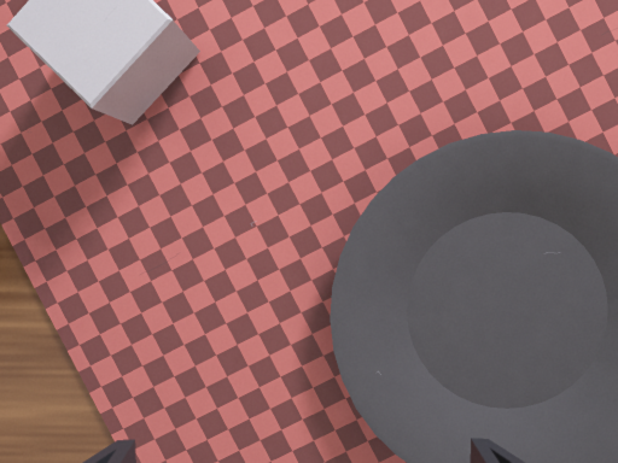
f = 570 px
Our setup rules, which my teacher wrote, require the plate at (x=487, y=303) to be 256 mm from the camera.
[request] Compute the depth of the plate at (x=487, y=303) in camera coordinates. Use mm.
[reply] 263 mm
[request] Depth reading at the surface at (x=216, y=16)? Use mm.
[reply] 268 mm
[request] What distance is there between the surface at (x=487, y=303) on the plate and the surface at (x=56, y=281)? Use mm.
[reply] 204 mm
